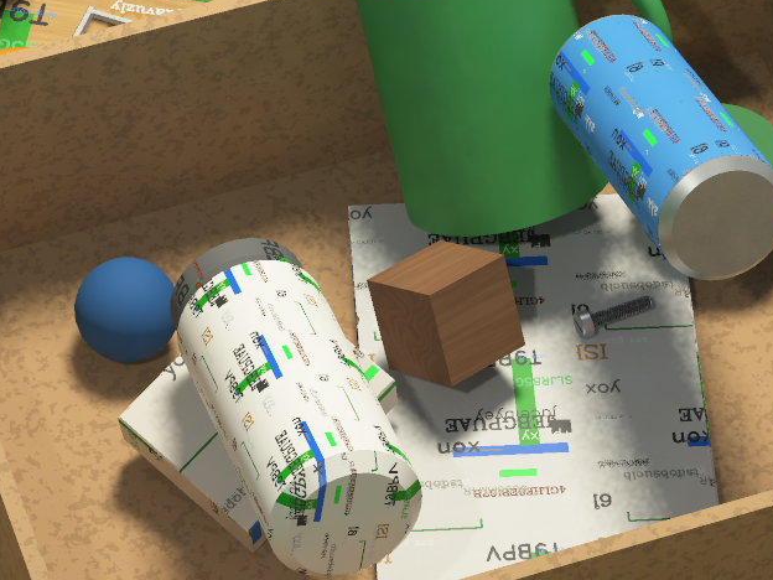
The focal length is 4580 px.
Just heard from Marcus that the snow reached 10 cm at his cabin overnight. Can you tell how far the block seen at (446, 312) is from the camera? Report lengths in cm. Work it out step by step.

Actual size ≈ 5.6 cm
Opposite edges: (379, 330), (513, 296)
Size in pixels = √((513 - 379)² + (330 - 296)²) = 138 px
Distance = focal length · actual size / size in pixels = 4580 · 5.6 / 138 = 185.9 cm
